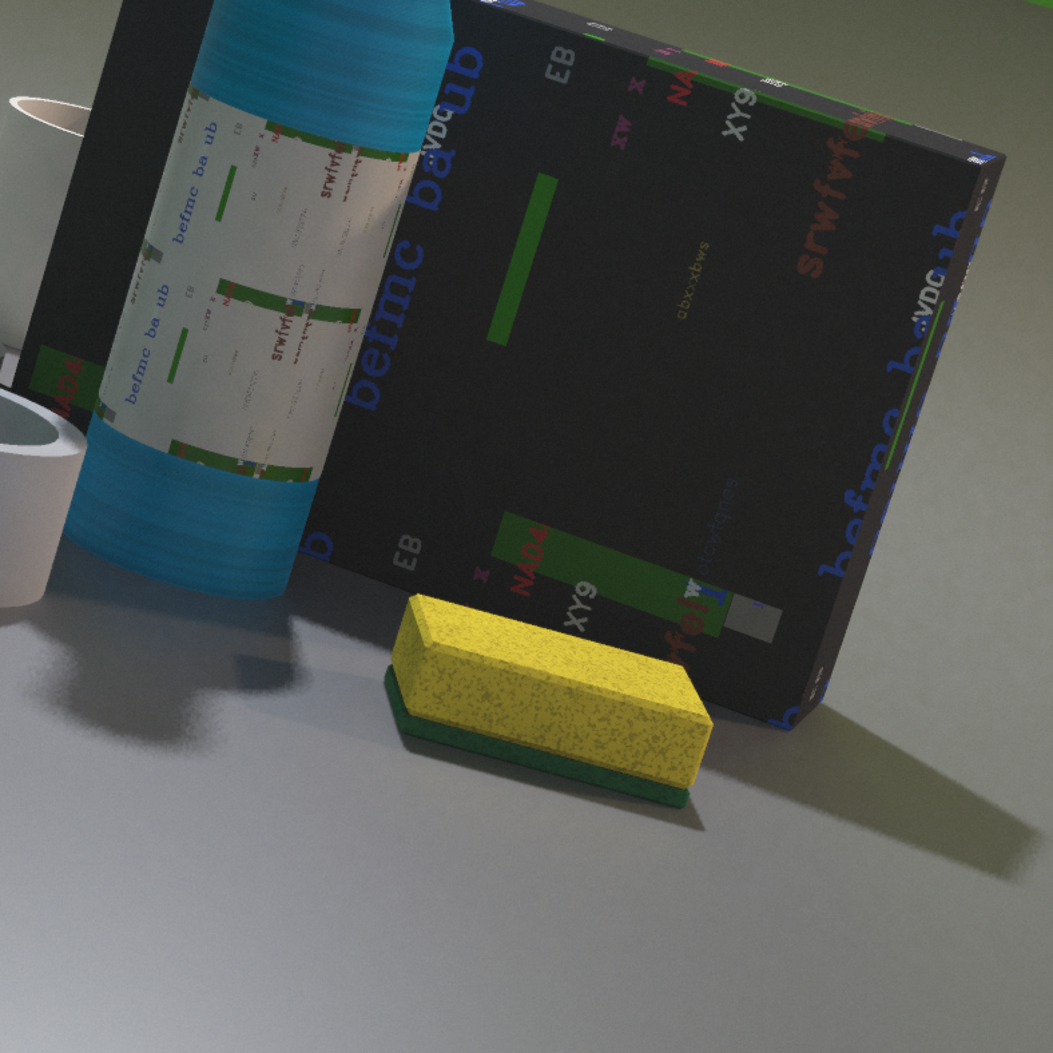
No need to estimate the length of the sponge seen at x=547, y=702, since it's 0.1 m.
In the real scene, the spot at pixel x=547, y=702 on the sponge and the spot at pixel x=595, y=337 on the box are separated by 0.2 m, point to point.
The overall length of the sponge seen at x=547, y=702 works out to 0.1 m.
